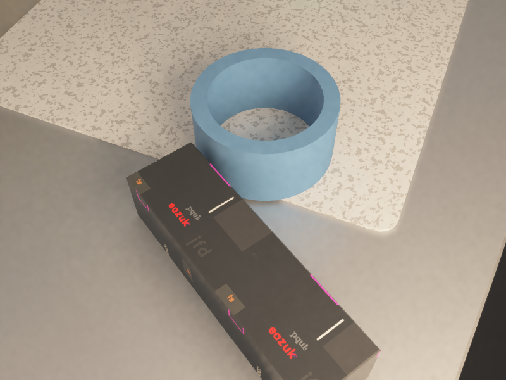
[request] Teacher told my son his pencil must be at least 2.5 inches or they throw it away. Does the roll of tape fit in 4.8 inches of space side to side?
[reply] Yes
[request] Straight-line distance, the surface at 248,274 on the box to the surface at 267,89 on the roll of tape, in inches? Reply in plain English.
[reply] The surface at 248,274 on the box and the surface at 267,89 on the roll of tape are 6.4 inches apart.
